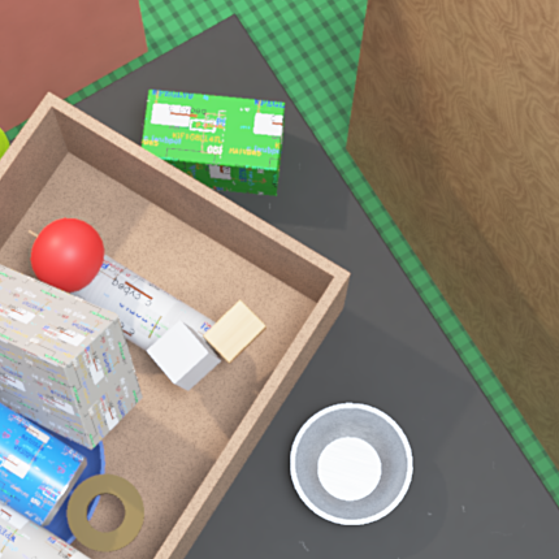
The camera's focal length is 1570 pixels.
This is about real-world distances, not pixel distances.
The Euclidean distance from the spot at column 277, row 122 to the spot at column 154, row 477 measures 0.33 m.
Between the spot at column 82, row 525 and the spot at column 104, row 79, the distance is 1.01 m.
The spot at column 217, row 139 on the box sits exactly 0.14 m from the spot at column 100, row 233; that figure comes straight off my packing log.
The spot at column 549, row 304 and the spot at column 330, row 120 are 0.55 m apart.
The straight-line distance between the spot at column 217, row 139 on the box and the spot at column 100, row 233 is 0.14 m.
